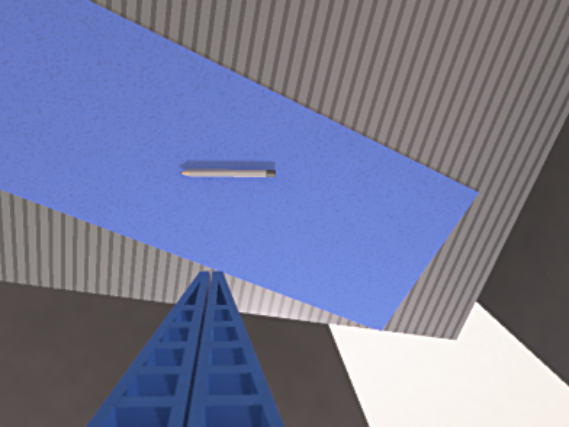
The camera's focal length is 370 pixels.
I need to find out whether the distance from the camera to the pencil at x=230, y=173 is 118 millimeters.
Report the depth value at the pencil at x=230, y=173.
About 415 millimeters.
